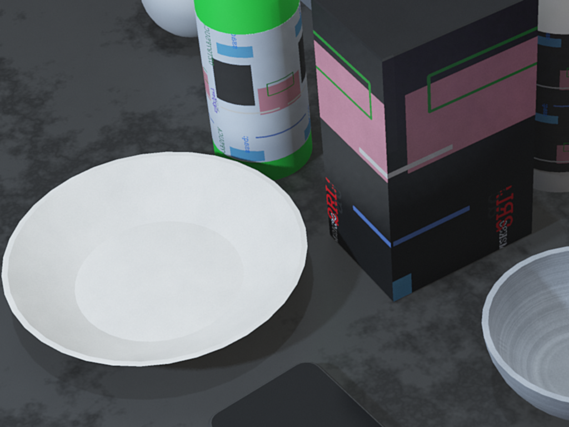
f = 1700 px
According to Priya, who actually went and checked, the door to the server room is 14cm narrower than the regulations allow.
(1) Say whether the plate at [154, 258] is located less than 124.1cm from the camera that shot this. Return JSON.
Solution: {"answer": true}
